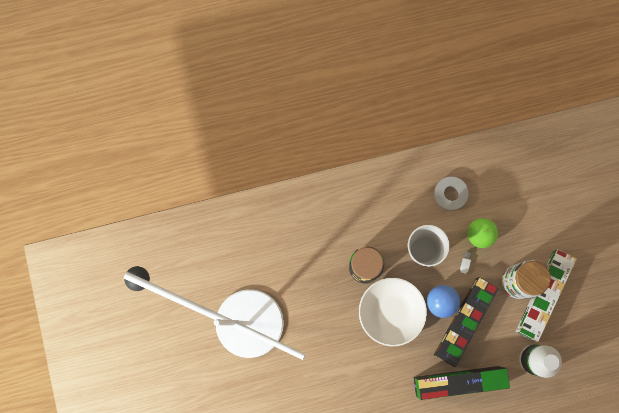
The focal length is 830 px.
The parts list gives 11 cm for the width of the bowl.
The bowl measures 11 cm across.
